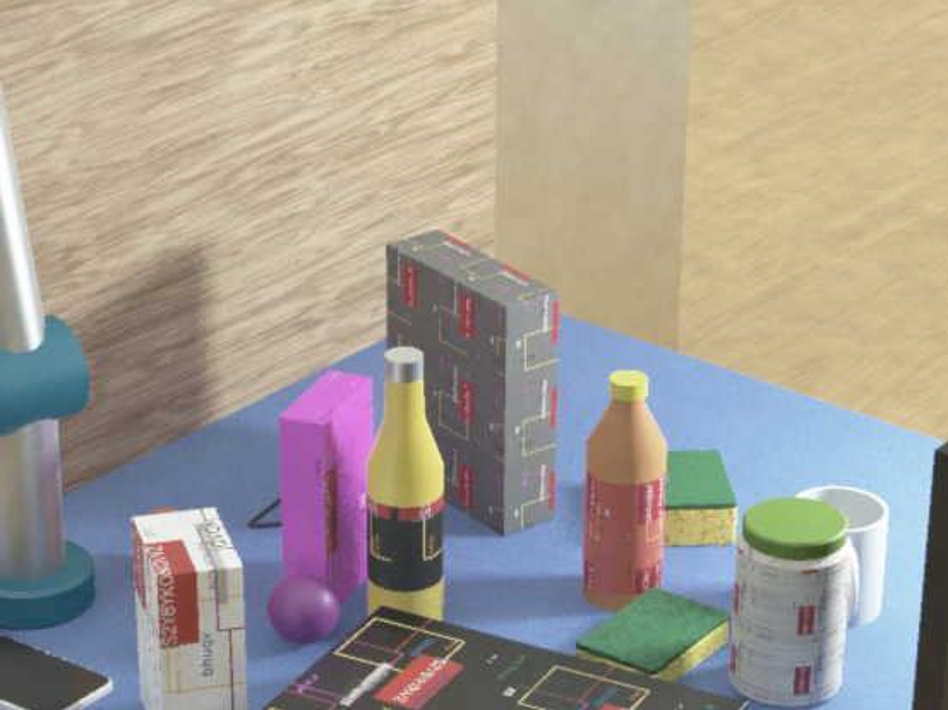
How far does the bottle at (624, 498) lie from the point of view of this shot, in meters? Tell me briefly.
Roughly 2.63 m.
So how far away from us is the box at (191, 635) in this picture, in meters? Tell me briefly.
2.4 m from the camera.
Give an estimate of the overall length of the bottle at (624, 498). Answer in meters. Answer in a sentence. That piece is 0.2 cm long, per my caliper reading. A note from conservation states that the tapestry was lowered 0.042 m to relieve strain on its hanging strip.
0.2 cm can't be right. It looks like about 0.2 m.
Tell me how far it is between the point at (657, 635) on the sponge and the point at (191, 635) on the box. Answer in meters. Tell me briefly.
About 0.39 m.
